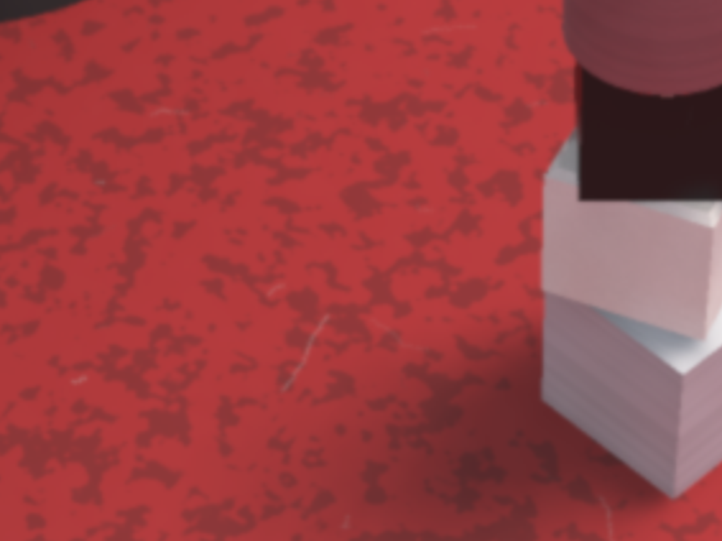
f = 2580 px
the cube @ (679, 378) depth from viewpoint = 398 millimeters.
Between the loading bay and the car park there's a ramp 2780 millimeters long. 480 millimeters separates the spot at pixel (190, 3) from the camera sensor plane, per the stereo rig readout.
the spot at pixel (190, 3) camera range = 480 millimeters.
